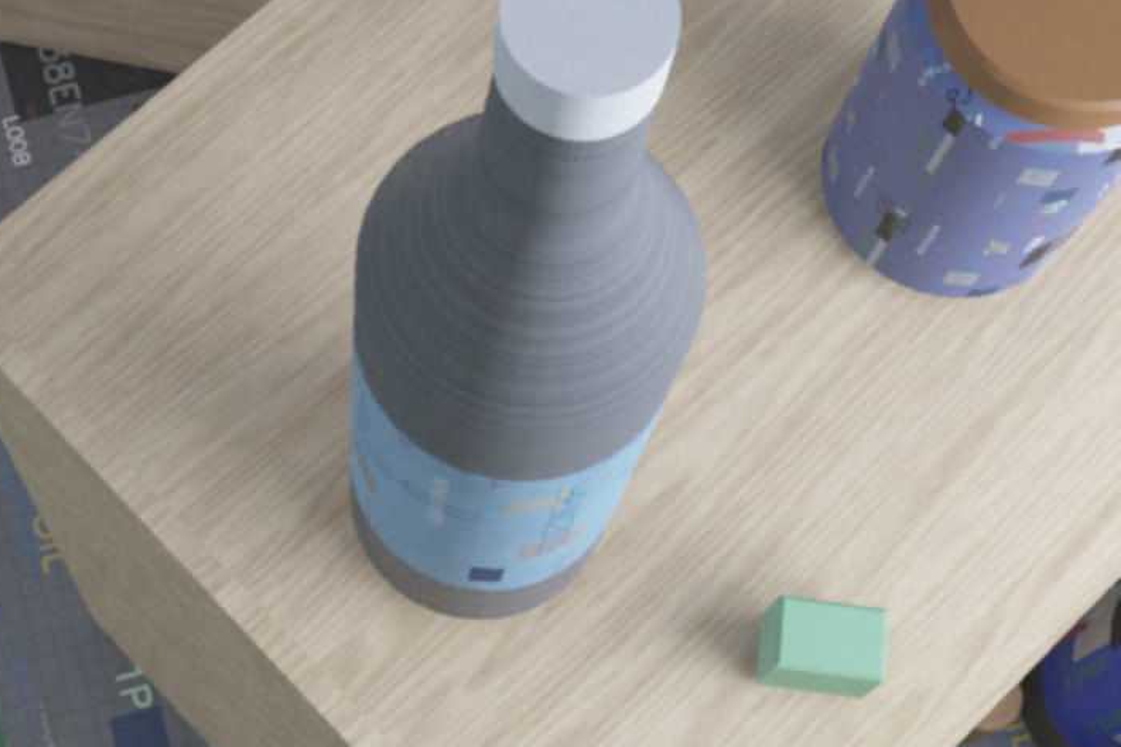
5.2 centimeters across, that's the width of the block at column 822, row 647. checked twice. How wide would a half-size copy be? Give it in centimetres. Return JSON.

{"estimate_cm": 2.6}

